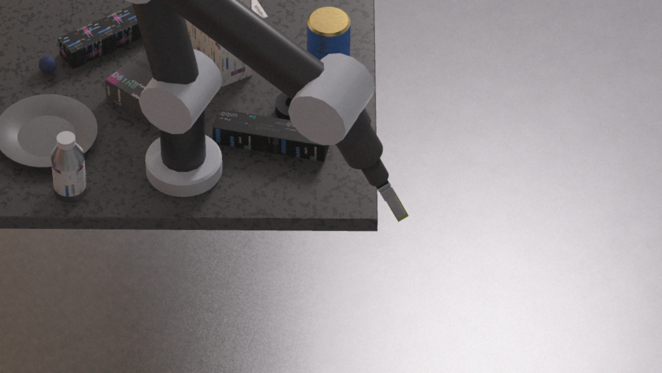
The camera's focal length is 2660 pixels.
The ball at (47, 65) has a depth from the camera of 4.54 m.
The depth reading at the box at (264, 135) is 4.41 m.
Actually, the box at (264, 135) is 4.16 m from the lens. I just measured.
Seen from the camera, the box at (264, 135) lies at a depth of 4.16 m.
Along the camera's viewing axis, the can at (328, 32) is 4.23 m out.
